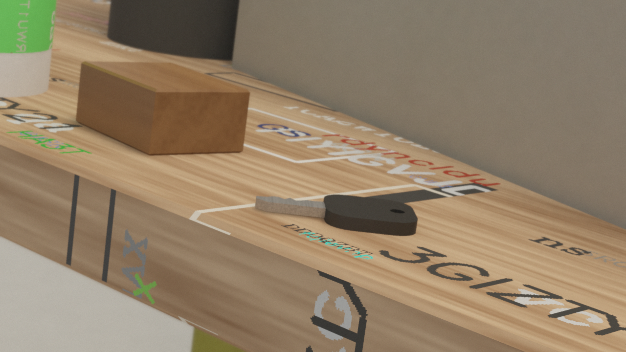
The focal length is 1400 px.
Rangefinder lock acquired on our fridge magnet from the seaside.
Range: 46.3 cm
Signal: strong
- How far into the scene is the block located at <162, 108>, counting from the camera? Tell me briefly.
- Roughly 41 cm from the viewpoint.
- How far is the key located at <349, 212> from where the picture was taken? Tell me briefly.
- 36.1 cm or so.
